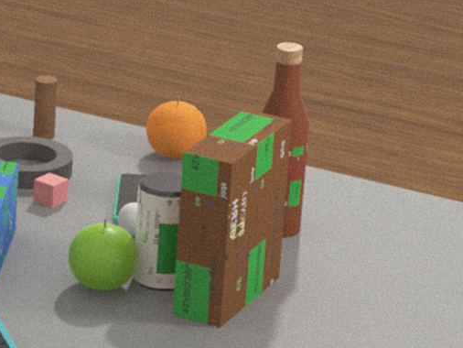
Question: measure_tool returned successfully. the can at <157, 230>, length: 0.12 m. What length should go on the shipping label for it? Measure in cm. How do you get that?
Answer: True size ≈ 12.0 cm, as given
There's nothing to calculate: the length is 12.0 cm.
